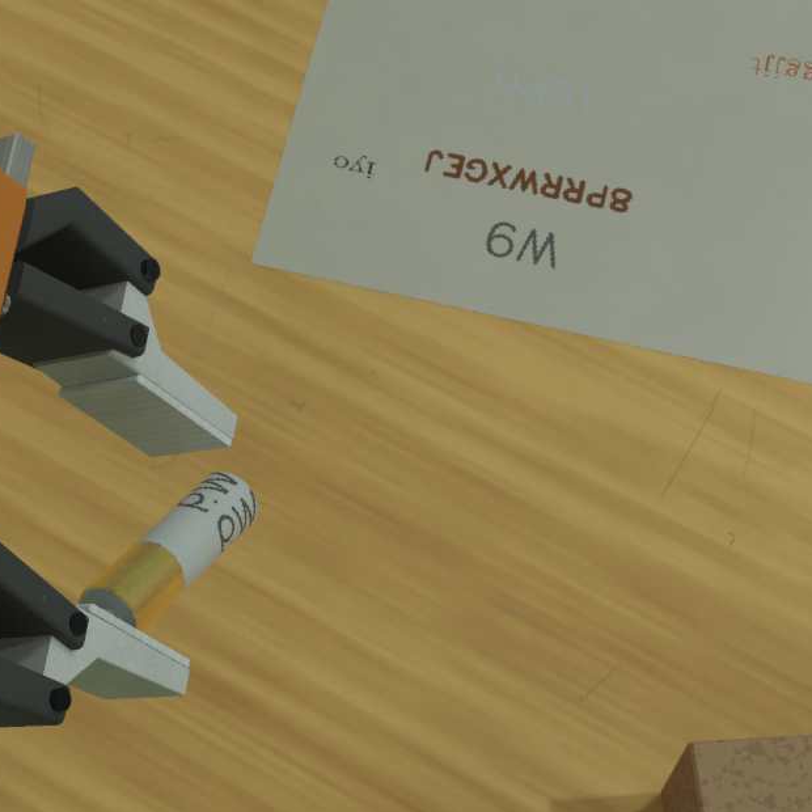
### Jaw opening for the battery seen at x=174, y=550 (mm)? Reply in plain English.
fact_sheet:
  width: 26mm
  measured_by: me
Using the given value, 26mm.

